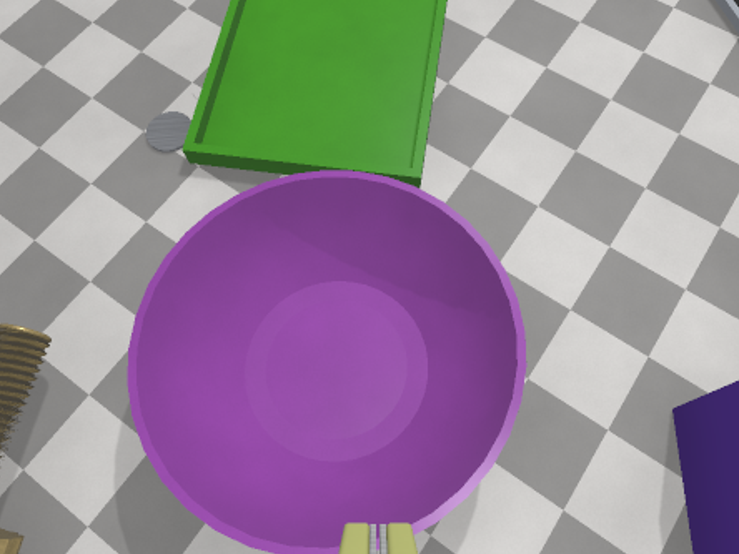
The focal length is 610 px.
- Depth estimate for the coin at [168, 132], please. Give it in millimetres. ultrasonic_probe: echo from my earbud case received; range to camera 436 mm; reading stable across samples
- 289 mm
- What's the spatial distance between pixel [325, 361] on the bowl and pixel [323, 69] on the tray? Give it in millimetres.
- 147 mm
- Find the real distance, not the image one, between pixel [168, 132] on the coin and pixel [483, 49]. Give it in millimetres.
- 159 mm
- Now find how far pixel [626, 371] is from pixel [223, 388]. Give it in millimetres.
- 158 mm
